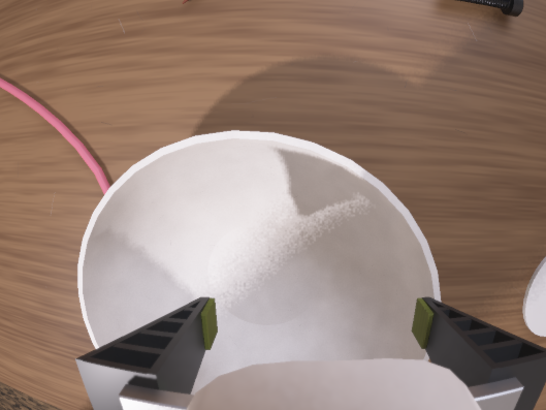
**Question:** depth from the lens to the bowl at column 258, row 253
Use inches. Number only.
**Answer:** 8.1

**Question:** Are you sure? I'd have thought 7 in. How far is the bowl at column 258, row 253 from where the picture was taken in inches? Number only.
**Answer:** 8.1

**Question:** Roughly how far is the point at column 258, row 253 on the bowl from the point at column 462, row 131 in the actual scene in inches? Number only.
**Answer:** 5.9

